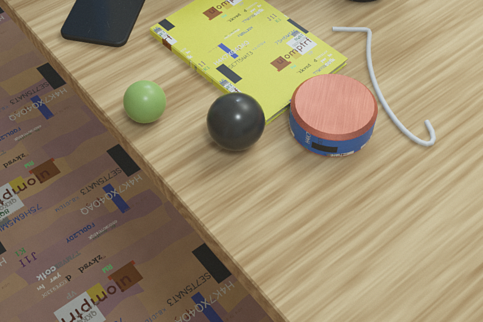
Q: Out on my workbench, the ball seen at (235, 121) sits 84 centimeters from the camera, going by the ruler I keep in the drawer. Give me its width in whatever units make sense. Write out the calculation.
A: Depth = 84.0 cm (from the question)
Opposite edges: (206, 121), (264, 121)
Size in pixels = 264 − 206 = 58 px
Focal length ≈ 660 px
Real size = depth × size in pixels / focal length = 84.0 × 58 / 660 = 7.4 cm
